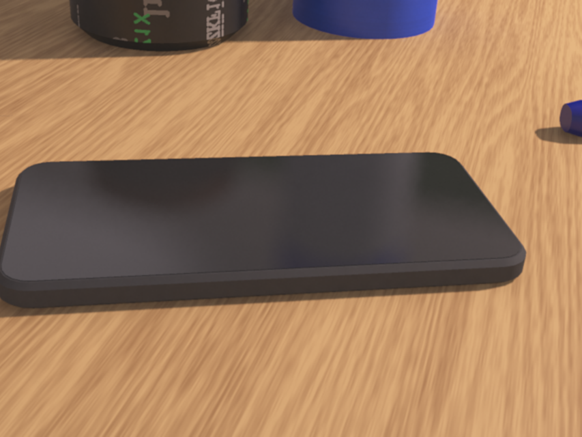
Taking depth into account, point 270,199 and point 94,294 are 64 millimetres apart.
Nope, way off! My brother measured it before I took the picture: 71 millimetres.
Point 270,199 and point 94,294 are 71 millimetres apart.
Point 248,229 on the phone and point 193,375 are 60 millimetres apart.
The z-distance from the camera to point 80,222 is 258 millimetres.
